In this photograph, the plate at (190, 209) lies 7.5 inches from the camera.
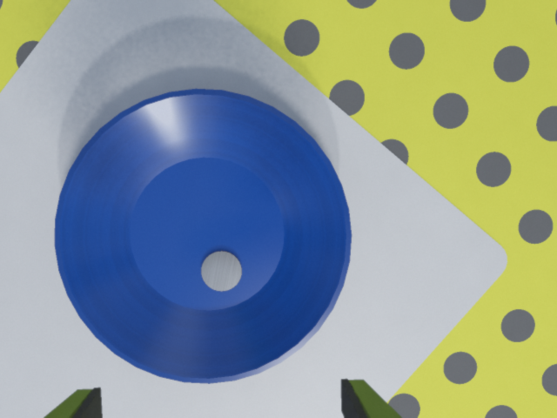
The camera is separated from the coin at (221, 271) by 7.6 inches.
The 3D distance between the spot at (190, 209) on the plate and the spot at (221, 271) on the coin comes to 1.2 inches.
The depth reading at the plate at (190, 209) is 7.5 inches.
